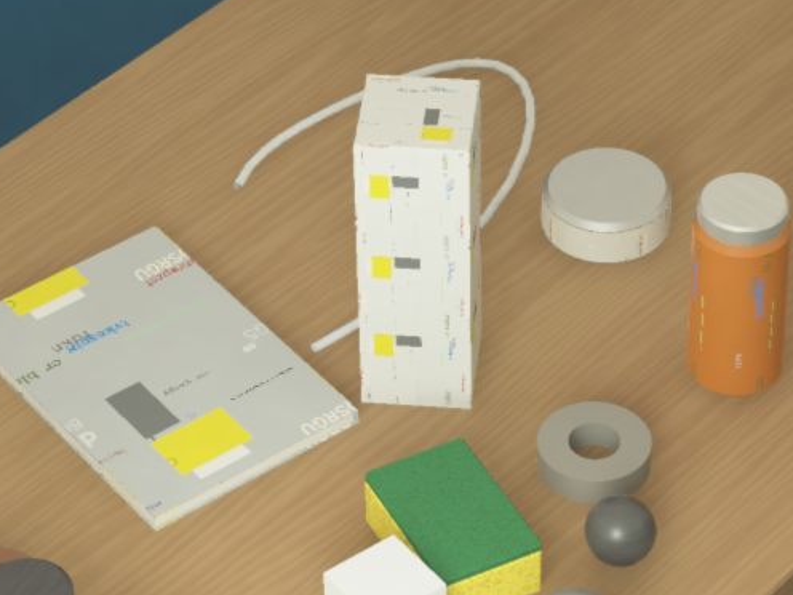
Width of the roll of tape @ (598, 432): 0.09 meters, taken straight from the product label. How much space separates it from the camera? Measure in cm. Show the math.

Real size ~ 9.0 cm (as stated)
Opposite edges: (537, 452), (649, 452)
Size in pixels = 649 - 537 = 112 px
Focal length ~ 3650 px
Distance = focal length * real size / size in pixels = 3650 * 9.0 / 112 = 293.3 cm
